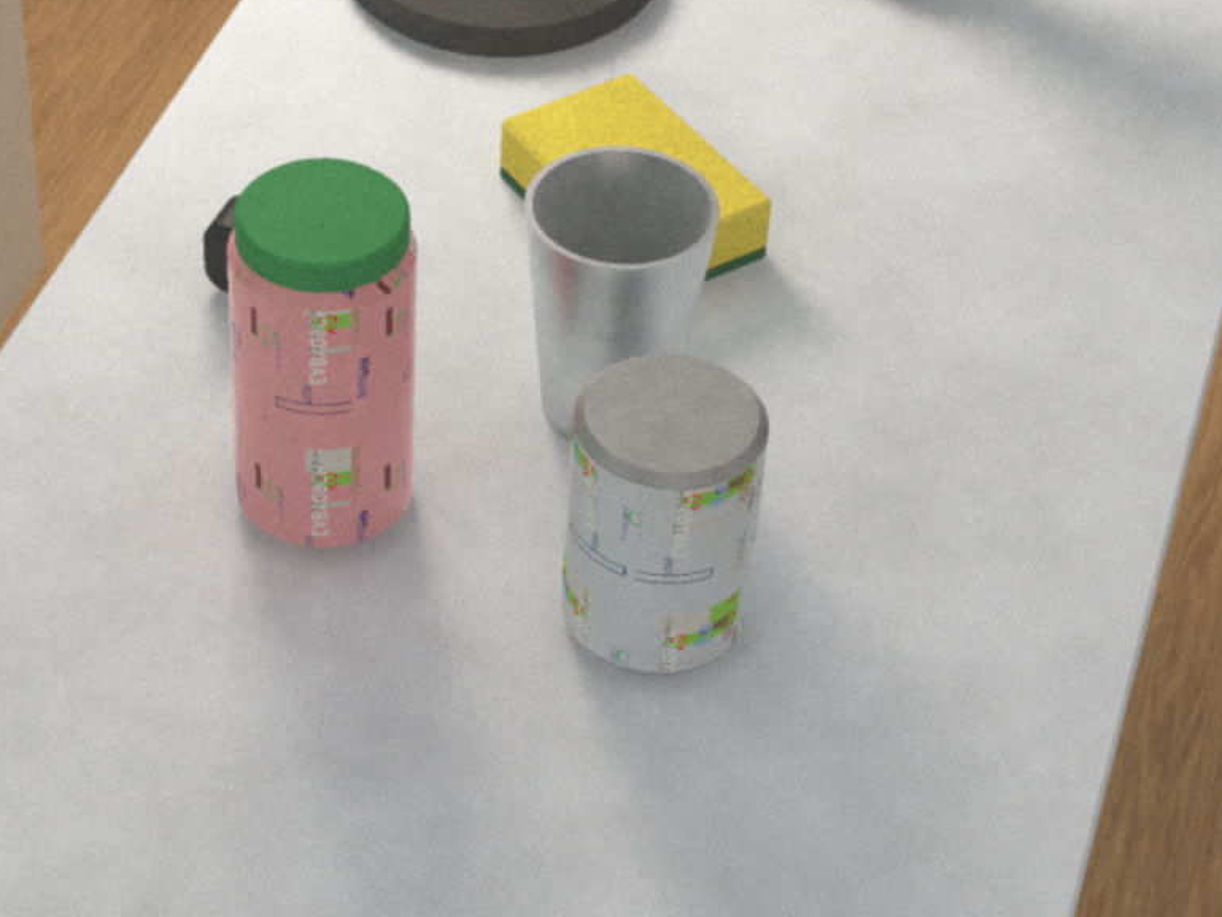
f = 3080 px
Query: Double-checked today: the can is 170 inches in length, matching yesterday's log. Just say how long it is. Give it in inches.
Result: That 170 inches doesn't fit this picture. I'd estimate 5 inches.
